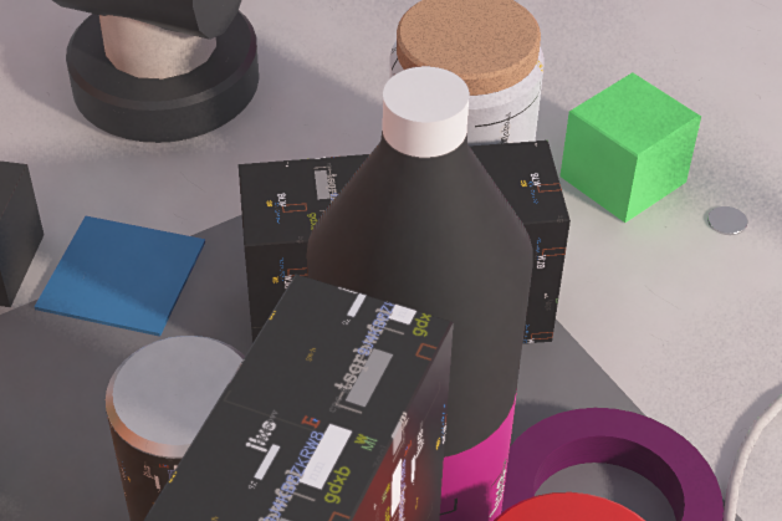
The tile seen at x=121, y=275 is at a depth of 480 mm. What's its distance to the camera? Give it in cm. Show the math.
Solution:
Depth: about 48.0 cm (given)
There's nothing to calculate: the depth is 48.0 cm.
